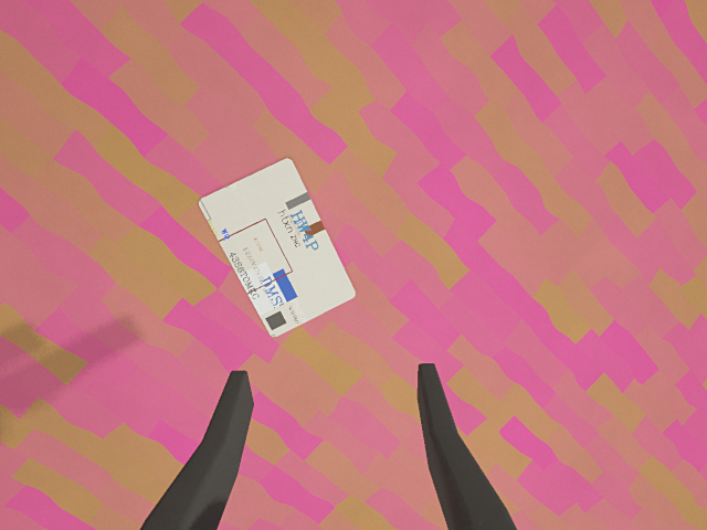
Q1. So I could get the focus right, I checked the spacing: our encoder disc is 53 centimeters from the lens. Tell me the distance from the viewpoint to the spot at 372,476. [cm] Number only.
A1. 29.7

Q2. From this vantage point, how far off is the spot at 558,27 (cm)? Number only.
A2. 26.3

